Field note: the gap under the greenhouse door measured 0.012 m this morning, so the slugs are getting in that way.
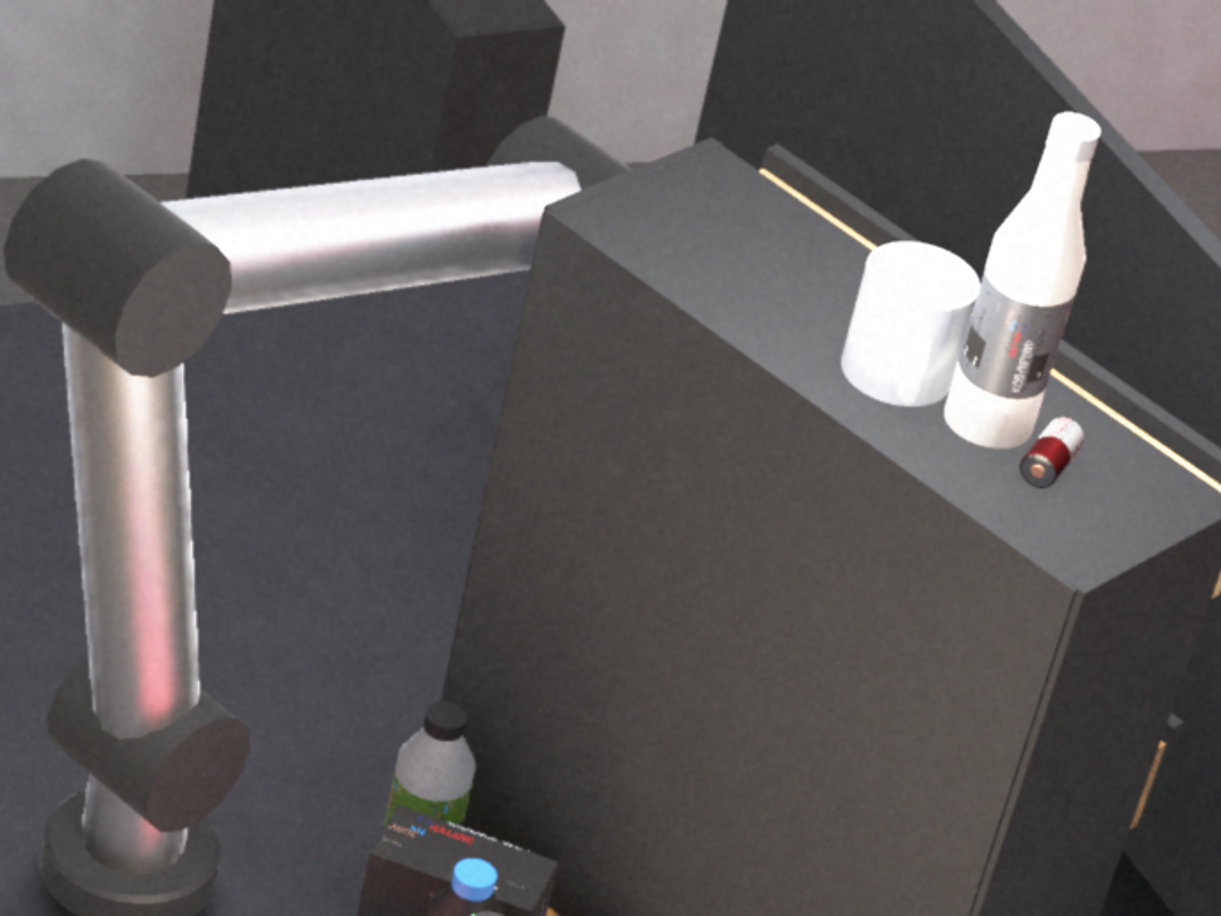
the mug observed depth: 2.82 m
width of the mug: 0.07 m
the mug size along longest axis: 0.11 m
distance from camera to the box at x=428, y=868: 3.13 m
